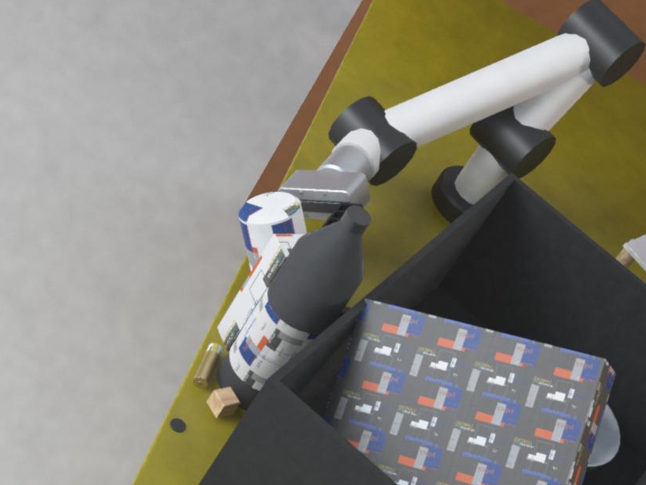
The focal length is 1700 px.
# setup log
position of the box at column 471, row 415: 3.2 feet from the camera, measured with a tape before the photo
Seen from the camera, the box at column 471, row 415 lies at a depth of 3.2 feet.
